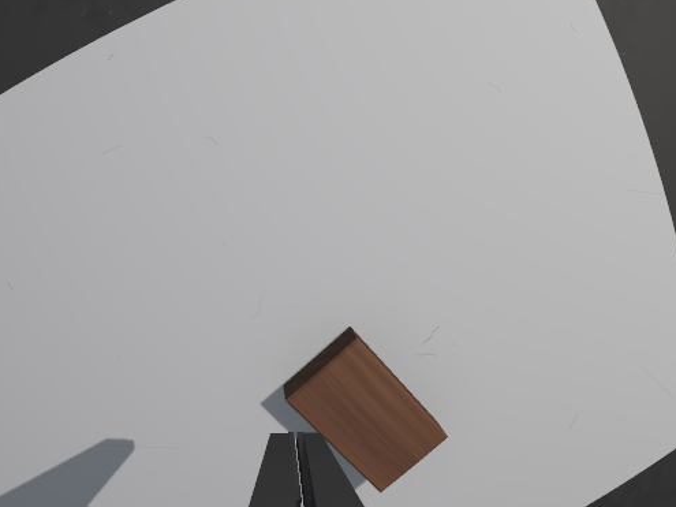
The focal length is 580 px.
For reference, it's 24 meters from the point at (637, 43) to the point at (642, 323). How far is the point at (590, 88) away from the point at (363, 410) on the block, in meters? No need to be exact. 0.22 meters
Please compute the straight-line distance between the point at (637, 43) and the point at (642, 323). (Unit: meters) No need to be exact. Roughly 0.17 meters. The 24 meters figure must have the wrong number or unit.
